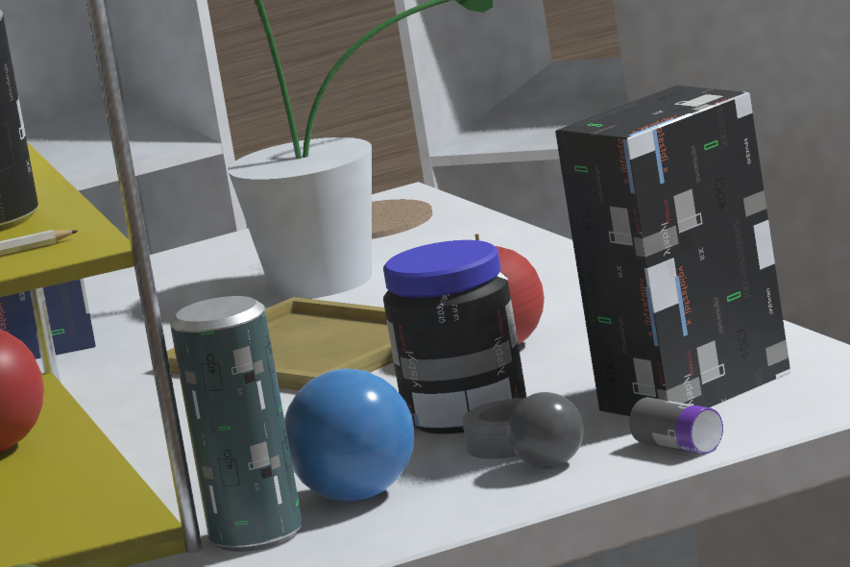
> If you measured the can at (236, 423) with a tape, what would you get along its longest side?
Roughly 0.14 m.
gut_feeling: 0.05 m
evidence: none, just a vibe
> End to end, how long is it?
Roughly 0.14 m.
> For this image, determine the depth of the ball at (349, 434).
Roughly 2.67 m.
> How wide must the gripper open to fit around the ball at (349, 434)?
Roughly 0.07 m.
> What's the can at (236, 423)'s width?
Roughly 0.05 m.
